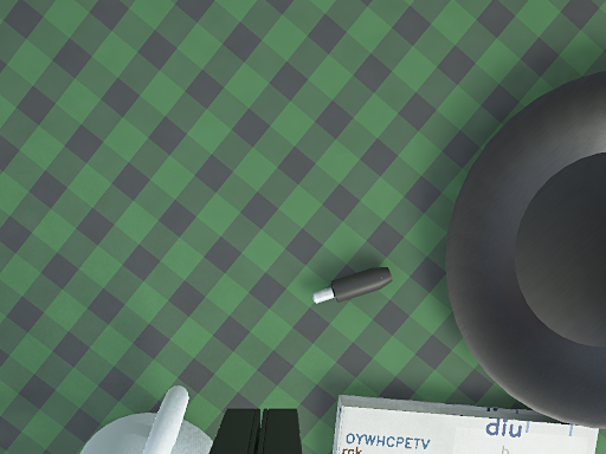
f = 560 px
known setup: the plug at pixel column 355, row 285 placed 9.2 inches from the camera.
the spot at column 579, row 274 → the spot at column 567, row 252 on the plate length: 0.4 inches
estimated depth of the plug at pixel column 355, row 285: 9.2 inches
